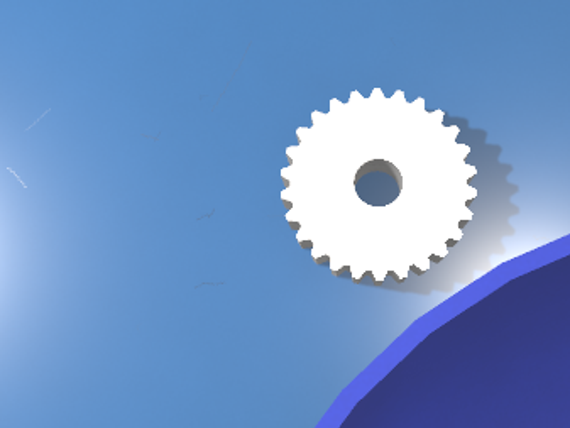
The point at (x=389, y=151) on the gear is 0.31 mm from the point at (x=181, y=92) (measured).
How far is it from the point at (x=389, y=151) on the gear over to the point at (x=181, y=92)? About 52 mm, going by the photo. Is 0.31 mm a typo?
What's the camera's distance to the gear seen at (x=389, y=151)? 176 mm
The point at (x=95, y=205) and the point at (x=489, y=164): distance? 91 mm
